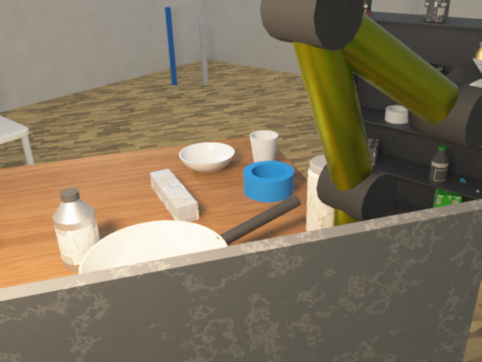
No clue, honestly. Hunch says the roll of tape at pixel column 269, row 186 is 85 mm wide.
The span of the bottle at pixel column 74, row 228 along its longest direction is 119 mm.
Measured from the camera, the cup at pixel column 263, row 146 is 1163 mm away.
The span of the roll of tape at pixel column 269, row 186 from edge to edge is 106 mm.
